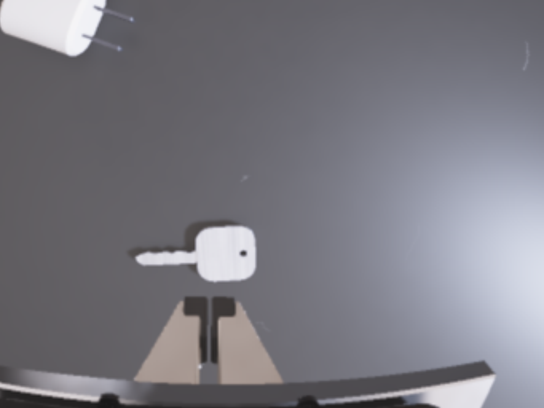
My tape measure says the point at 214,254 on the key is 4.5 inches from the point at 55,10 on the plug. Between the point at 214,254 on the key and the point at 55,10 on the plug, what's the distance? 4.5 inches
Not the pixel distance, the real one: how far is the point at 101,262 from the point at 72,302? about 1.1 inches
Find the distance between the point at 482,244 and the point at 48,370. about 9.3 inches
